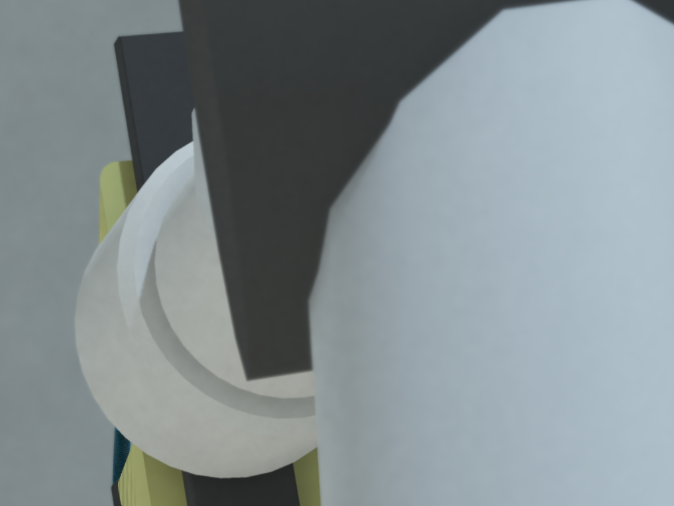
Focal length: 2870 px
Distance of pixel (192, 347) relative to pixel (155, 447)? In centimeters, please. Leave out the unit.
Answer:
4.6
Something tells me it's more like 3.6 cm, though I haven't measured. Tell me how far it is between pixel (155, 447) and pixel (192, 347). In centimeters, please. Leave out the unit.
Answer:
4.6
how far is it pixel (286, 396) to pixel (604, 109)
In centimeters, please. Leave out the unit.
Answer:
18.7
